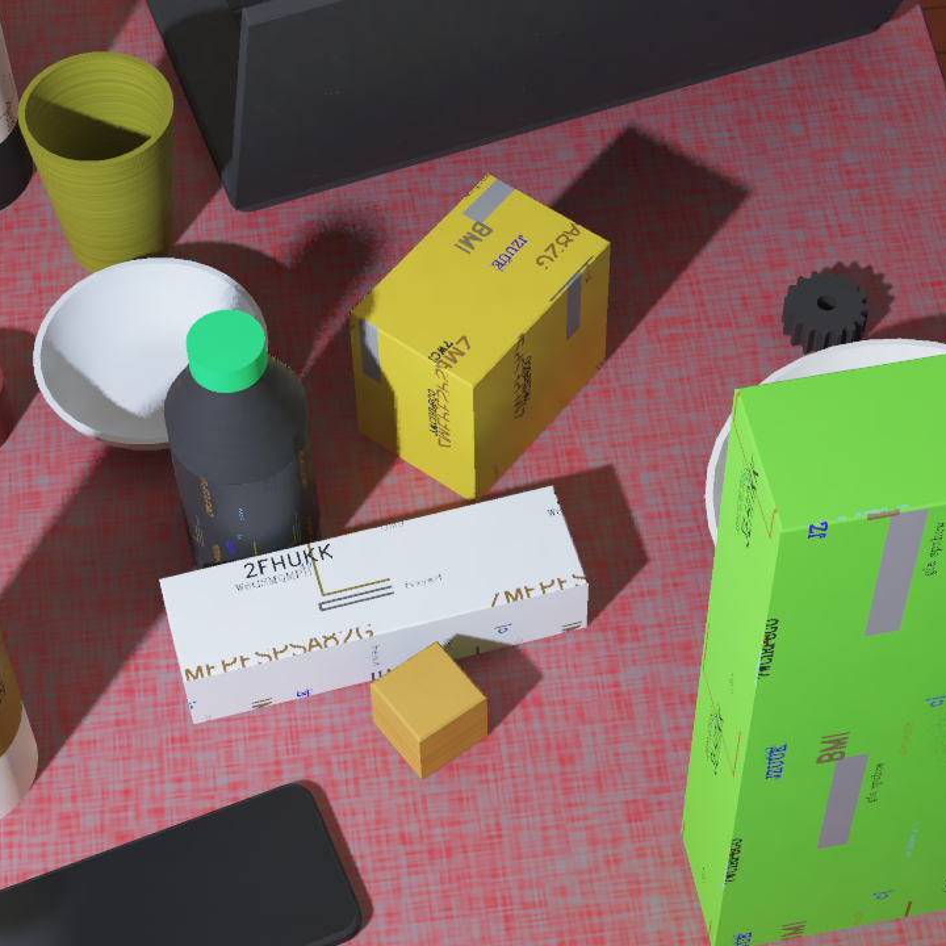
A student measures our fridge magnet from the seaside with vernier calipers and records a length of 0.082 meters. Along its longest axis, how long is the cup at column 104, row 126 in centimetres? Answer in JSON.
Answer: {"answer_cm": 9.3}
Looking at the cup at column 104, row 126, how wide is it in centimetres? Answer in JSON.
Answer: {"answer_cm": 5.9}
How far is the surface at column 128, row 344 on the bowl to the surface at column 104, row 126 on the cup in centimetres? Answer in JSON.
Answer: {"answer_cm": 10.2}
